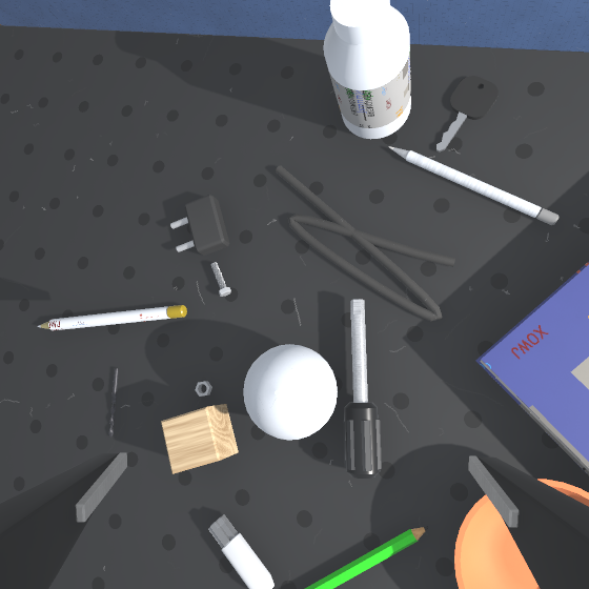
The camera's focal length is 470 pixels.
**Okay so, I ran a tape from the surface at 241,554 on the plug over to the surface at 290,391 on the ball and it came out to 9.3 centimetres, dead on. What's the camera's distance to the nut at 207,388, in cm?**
approx. 25.4 cm

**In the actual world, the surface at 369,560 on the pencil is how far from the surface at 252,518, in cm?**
approx. 6.1 cm

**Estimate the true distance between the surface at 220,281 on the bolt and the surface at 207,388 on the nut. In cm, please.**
approx. 5.9 cm

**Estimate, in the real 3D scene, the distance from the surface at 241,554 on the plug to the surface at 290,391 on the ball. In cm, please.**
9.3 cm

